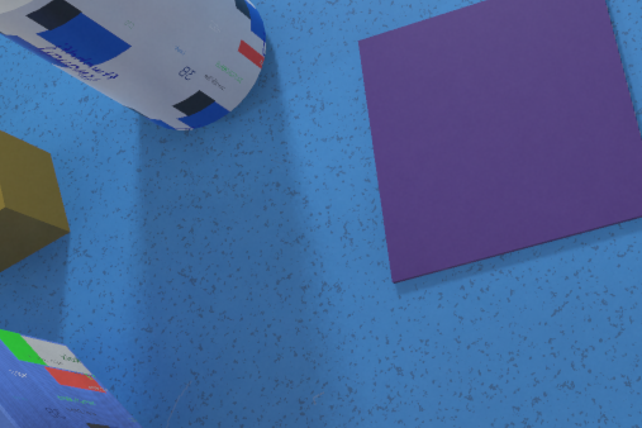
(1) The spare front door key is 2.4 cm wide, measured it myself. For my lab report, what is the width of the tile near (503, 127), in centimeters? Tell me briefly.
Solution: 9.9 cm
